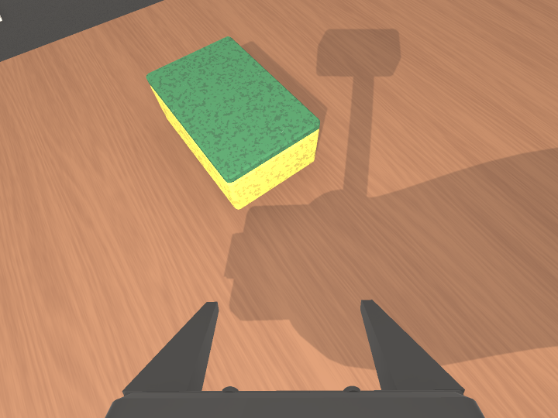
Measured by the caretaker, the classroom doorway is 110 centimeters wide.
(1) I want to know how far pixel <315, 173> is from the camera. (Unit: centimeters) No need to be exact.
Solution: 21 centimeters from the camera.
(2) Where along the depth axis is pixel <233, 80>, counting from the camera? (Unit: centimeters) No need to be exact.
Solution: 19 centimeters, roughly.
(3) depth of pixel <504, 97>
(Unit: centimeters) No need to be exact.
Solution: 23 centimeters or so.
